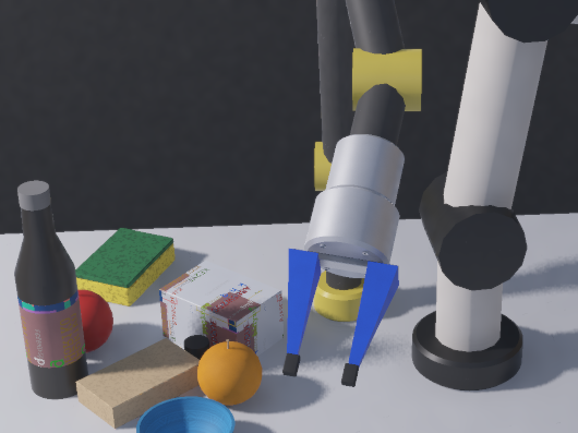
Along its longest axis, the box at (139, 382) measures 12 cm.
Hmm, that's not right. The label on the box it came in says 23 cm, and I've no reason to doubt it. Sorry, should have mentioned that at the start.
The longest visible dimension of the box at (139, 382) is 23 cm.
